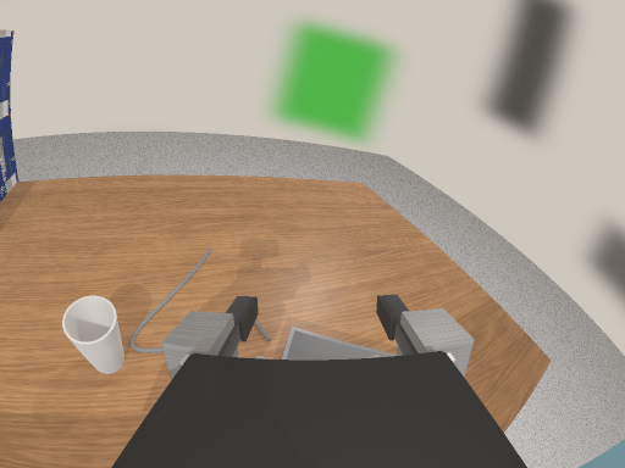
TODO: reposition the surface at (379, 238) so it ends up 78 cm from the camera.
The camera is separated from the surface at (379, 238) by 71.2 cm.
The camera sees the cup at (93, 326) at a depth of 25.2 cm.
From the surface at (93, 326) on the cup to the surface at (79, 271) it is 16.3 cm.
